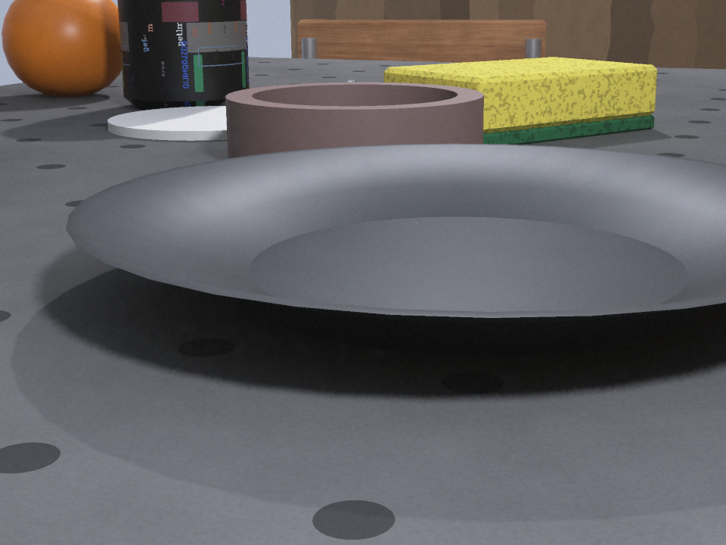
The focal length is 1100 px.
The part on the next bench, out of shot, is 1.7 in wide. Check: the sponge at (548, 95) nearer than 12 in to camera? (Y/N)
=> N
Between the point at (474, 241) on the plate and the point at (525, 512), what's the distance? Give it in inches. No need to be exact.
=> 5 in
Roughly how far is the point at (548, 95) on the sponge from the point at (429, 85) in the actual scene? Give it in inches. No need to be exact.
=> 2 in
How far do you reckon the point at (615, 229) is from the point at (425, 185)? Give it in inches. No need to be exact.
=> 2 in
